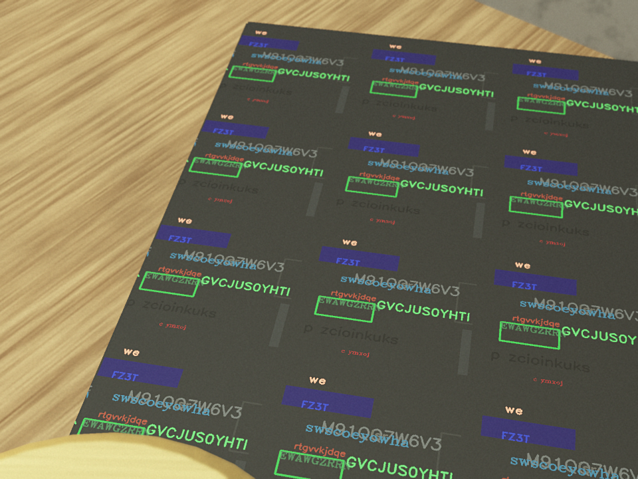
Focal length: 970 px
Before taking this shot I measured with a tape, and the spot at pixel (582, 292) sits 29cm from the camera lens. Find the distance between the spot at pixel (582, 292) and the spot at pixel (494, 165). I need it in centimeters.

Roughly 6cm

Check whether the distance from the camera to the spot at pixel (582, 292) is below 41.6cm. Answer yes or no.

Yes

